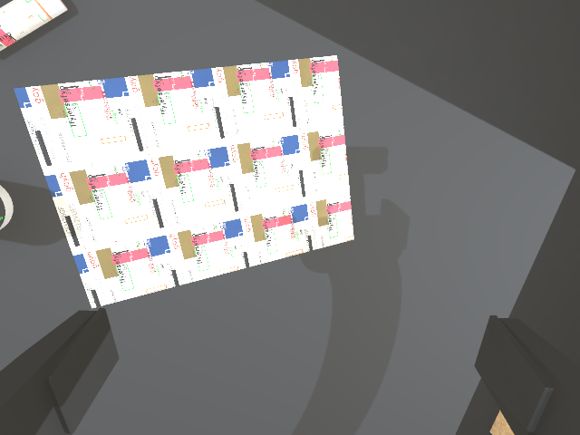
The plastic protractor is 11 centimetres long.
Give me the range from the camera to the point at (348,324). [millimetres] 446mm.
